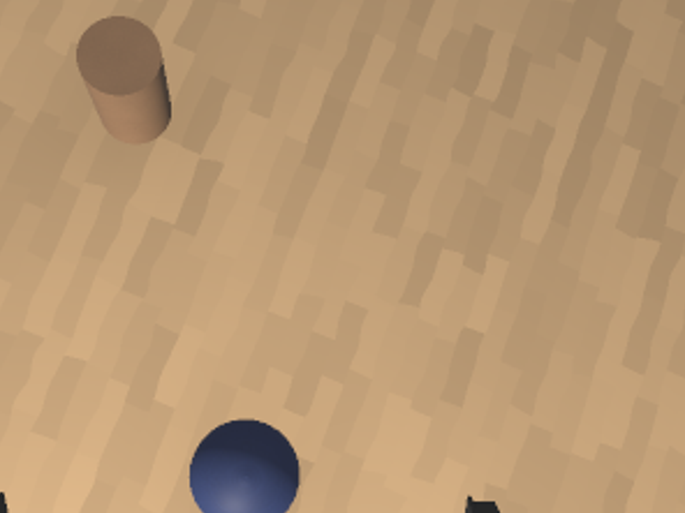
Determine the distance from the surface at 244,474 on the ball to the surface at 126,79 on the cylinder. 15.2 centimetres.
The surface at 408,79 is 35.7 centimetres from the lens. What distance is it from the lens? 35.7 centimetres.
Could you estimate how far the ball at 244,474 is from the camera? 26.5 centimetres.
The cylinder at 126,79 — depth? 28.3 centimetres.
